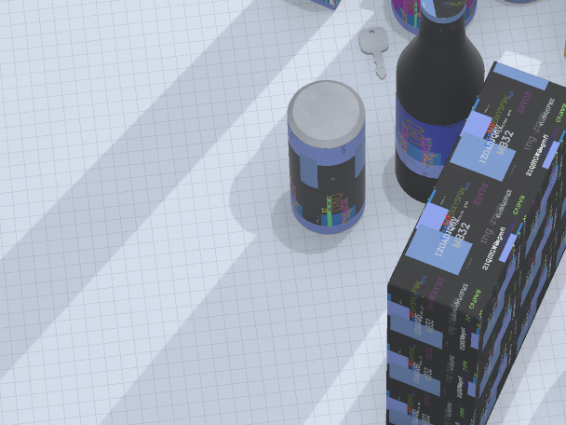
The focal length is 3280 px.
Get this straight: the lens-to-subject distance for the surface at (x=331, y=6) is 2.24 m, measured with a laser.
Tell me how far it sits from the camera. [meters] That's given as 2.24 m.
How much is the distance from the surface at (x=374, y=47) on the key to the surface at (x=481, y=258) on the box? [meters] I get 0.34 m.
